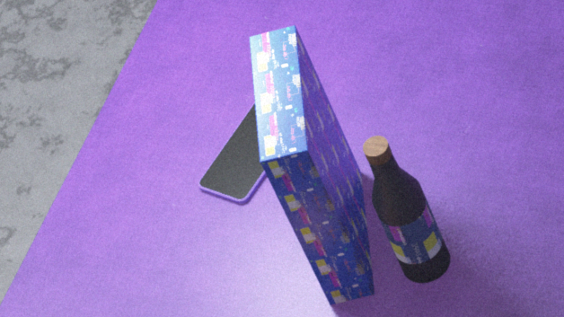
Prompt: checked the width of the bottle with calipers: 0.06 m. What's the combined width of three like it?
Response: That would be 0.18 m.

